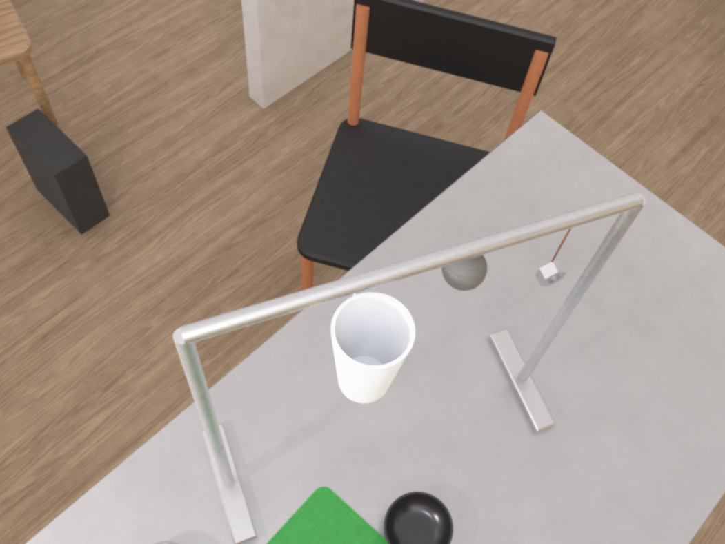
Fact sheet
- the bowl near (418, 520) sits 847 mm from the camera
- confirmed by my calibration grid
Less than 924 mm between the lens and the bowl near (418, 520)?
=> Yes.
